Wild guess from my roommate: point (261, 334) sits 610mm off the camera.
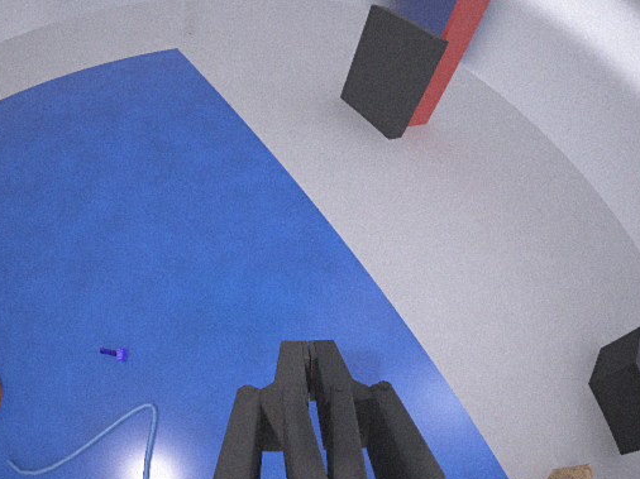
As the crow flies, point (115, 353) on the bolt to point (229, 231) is 195mm.
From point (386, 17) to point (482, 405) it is 1889mm.
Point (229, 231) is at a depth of 382mm.
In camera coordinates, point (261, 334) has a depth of 317mm.
